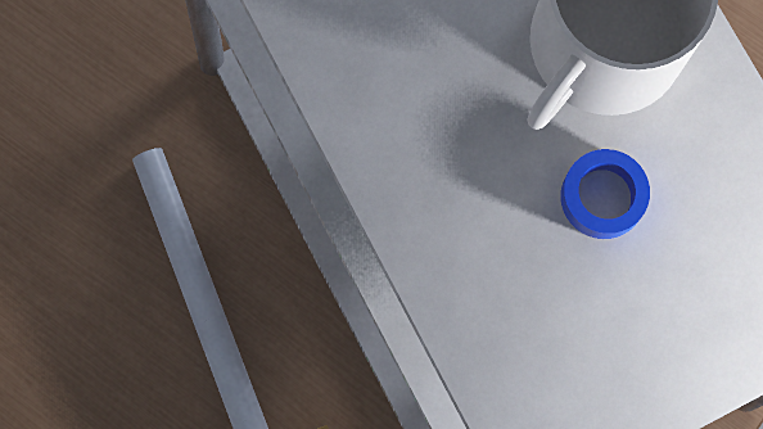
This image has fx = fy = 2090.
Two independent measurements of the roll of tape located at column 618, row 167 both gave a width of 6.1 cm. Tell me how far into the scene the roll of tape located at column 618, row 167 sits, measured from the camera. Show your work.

Real size: about 6.1 cm (as stated)
Endpoints: (573, 225), (637, 161)
Size in pixels = sqrt((637 - 573)^2 + (225 - 161)^2) = 91 px
Depth = focal length * real size / size in pixels = 2090 * 6.1 / 91 = 140.1 cm
